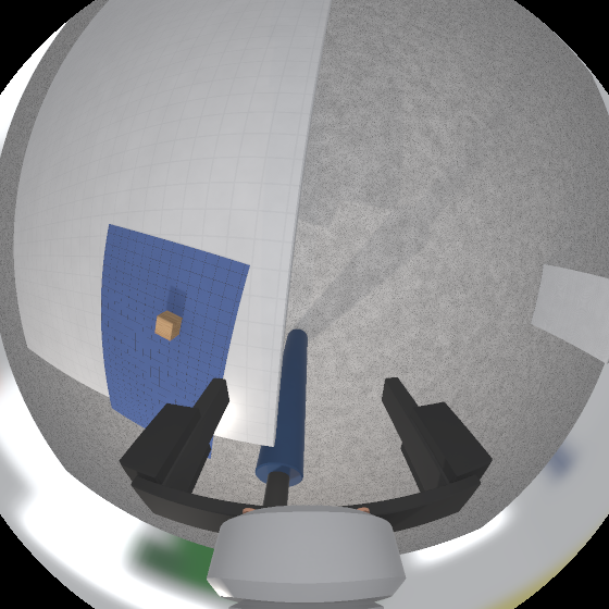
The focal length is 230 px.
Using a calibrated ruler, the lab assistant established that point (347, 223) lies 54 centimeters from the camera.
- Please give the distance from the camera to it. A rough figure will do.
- 54 centimeters.
